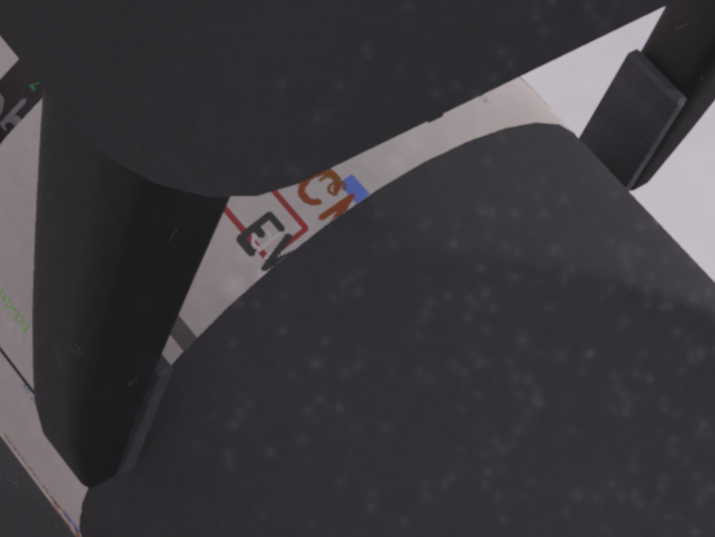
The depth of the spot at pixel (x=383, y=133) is 18.5 centimetres.
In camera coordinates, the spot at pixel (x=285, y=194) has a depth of 25.5 centimetres.
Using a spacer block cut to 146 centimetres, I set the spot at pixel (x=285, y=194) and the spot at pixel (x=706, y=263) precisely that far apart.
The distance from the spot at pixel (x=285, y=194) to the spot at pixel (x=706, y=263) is 146 centimetres.
